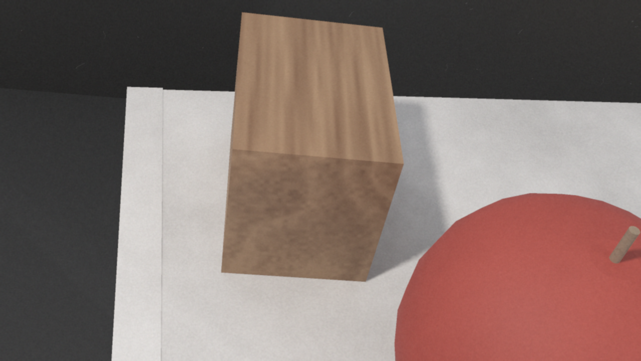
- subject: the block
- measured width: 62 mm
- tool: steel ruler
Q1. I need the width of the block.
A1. 62 mm

